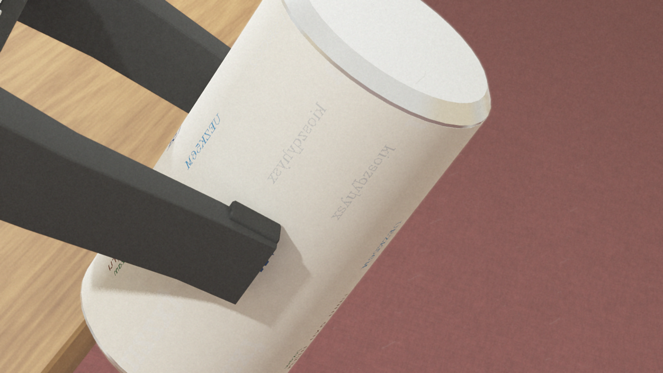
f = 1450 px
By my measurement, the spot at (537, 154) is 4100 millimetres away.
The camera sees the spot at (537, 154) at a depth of 4100 millimetres.
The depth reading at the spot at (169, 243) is 496 millimetres.
